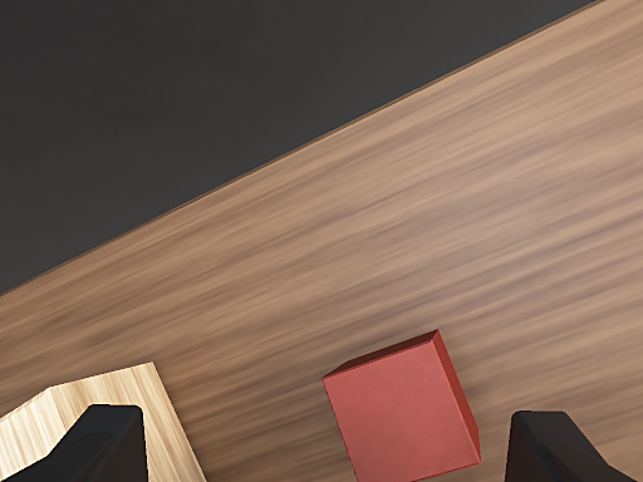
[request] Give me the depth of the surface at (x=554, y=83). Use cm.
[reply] around 13.9 cm
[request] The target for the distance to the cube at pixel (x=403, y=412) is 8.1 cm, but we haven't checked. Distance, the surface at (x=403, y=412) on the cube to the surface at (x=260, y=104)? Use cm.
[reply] around 34.6 cm
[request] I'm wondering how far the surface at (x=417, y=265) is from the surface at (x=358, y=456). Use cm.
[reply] around 5.6 cm
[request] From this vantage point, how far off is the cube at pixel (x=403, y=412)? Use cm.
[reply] around 11.5 cm
